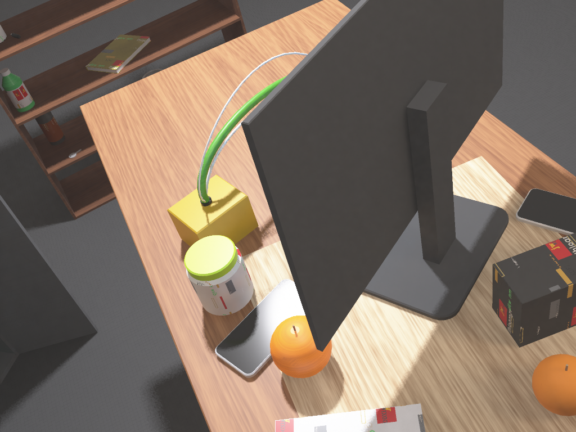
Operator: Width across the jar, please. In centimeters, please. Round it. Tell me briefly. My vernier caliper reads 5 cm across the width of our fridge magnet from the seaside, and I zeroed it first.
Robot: 8 cm
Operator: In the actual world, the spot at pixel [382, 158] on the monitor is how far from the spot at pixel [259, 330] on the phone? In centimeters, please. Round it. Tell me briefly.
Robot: Approximately 32 cm.
